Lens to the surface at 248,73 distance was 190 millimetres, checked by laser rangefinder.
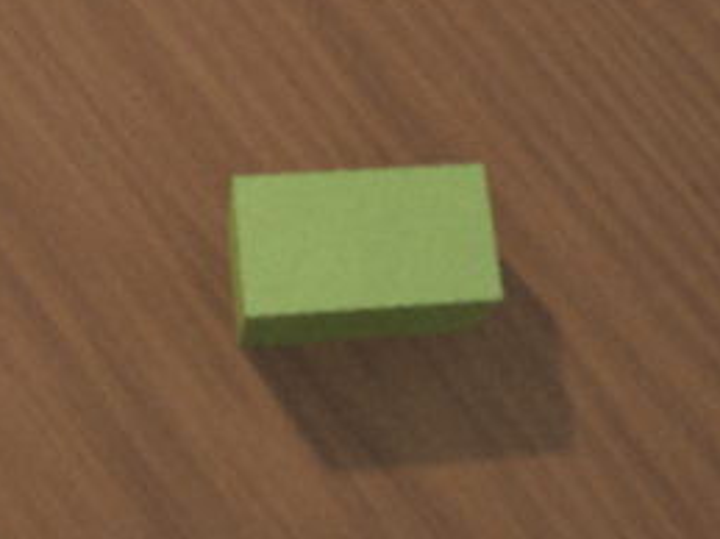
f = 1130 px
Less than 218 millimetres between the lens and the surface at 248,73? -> Yes
